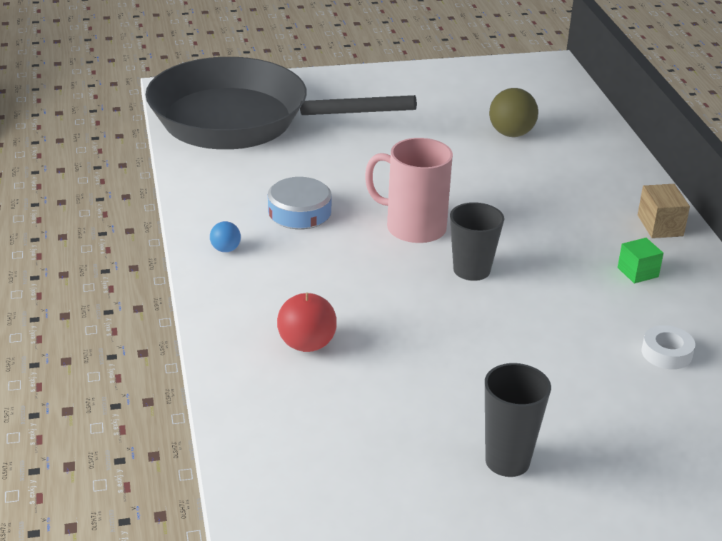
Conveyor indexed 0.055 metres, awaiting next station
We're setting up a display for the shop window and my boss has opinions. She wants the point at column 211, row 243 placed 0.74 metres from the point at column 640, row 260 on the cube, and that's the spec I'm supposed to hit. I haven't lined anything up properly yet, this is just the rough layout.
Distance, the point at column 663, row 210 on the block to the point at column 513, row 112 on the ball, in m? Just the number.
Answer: 0.3
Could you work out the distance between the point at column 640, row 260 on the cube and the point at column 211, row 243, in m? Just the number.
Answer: 0.54
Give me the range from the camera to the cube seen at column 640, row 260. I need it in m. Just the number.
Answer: 1.54
